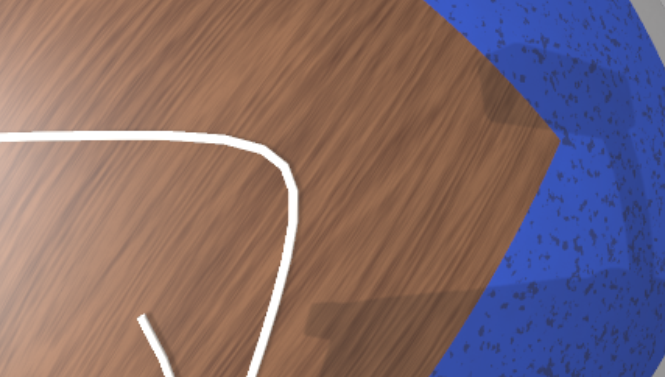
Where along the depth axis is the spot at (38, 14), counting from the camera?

I'd estimate 138 mm.

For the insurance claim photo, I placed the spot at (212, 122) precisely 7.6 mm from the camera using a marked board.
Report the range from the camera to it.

7.6 mm can't be right. It looks like about 158 mm.

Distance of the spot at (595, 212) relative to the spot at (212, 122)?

About 208 mm.

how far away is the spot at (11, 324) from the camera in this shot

Its depth is about 128 mm.

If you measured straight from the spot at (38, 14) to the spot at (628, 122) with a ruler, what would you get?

Looks like 320 mm.

